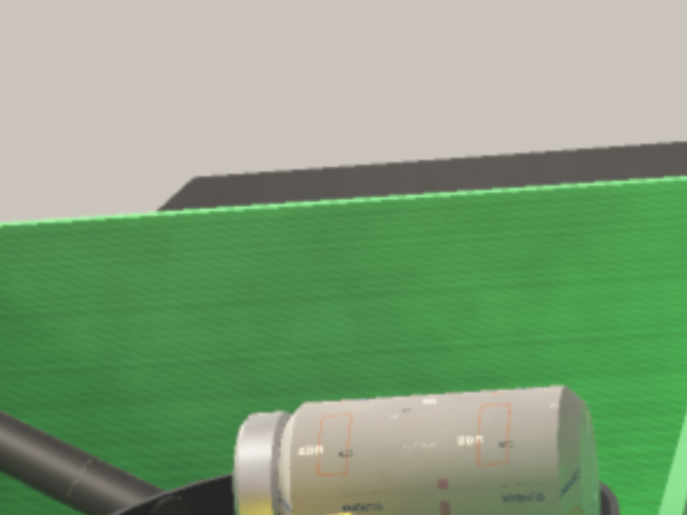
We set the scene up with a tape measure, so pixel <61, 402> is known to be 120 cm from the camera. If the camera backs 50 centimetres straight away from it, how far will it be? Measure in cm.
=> 170 centimetres.
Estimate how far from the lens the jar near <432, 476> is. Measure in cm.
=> 81.2 centimetres.
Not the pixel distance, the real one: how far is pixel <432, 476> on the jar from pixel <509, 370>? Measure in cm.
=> 35.2 centimetres.
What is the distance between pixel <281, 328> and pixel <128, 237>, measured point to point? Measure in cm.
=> 7.1 centimetres.
